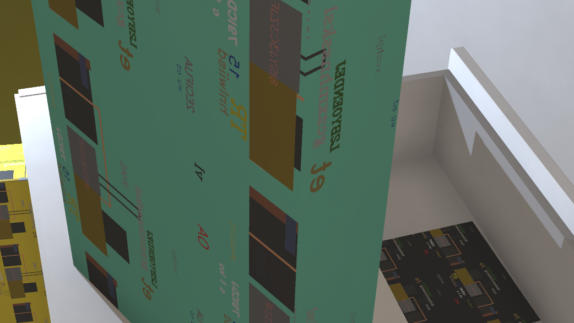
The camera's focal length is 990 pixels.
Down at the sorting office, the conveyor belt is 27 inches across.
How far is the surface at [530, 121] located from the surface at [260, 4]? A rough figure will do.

approx. 33 inches

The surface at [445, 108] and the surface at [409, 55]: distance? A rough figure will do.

approx. 15 inches

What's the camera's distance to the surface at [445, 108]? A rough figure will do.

approx. 35 inches

